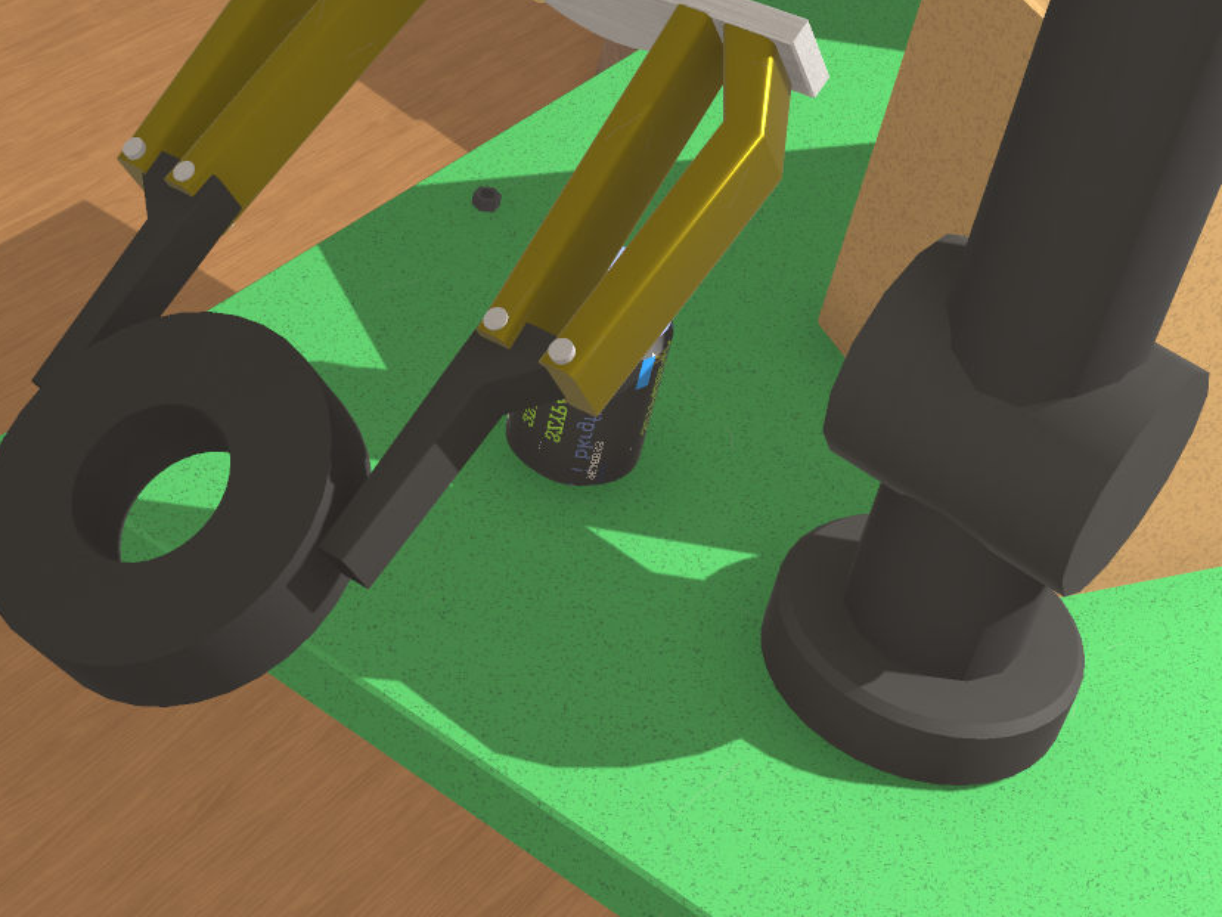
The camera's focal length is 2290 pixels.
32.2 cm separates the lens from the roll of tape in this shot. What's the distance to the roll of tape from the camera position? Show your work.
Depth = 32.2 cm (as stated)
There's nothing to calculate: the depth is 32.2 cm.
